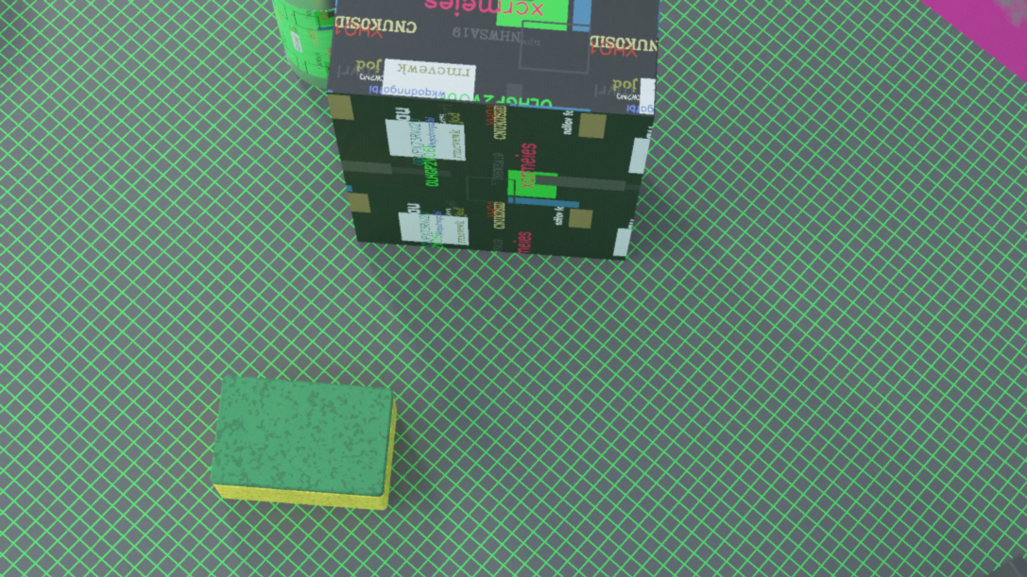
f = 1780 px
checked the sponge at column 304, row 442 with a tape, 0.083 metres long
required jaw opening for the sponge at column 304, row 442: 0.059 metres
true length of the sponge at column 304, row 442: 0.083 metres
